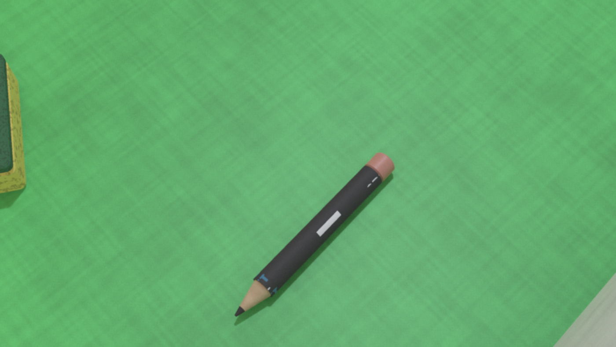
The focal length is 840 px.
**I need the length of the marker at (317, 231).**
10.8 centimeters

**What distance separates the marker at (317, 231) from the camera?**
39.8 centimeters

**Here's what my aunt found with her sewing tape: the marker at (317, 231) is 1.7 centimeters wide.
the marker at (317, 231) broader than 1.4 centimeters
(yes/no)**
Yes

